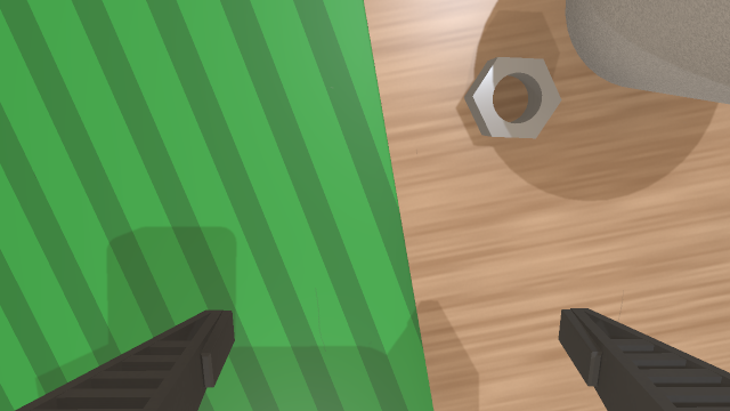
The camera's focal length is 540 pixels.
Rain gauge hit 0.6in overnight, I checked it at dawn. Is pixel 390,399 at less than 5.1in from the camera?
No.
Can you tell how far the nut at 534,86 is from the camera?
I'd estimate 7.1in.
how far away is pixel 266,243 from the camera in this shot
Estimated at 7.7in.
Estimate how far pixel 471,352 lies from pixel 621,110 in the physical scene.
I'd say 4.1in.
